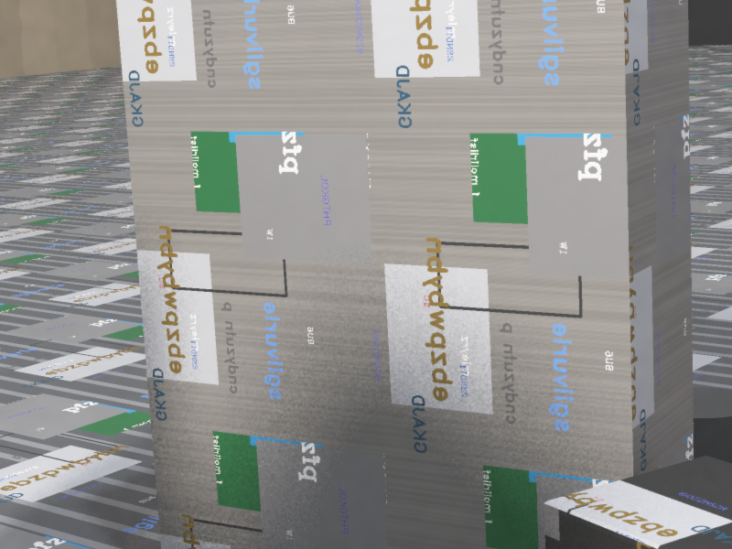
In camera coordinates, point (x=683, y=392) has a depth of 20.4 inches.
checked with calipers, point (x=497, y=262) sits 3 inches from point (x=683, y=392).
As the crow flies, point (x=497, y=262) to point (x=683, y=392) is 3 inches.
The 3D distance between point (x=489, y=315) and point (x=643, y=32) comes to 3.7 inches.
